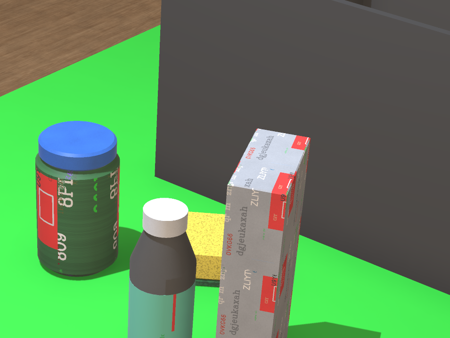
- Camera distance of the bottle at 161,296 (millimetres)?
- The bottle at 161,296 has a depth from the camera of 725mm.
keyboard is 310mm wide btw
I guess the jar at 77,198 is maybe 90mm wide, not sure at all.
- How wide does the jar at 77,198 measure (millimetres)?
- The width of the jar at 77,198 is 64mm.
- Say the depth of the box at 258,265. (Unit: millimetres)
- The distance between the lens and the box at 258,265 is 694mm.
